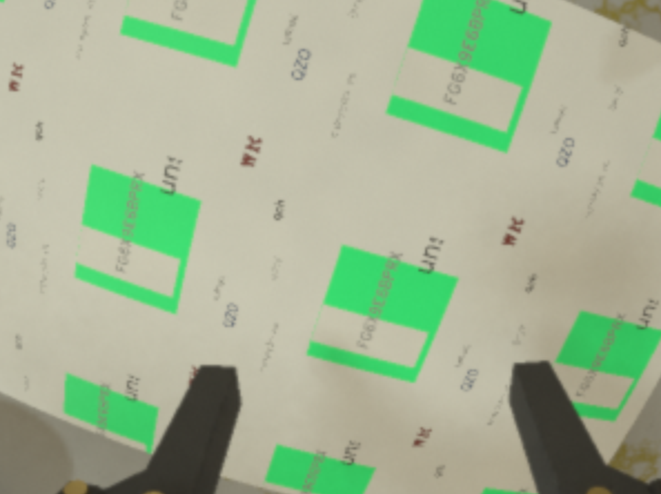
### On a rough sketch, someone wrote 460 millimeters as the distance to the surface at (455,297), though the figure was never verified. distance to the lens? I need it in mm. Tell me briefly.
Seen from the camera, the surface at (455,297) lies at a depth of 188 millimeters.

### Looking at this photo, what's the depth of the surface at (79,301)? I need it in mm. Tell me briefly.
The surface at (79,301) sits 197 millimeters from the camera.

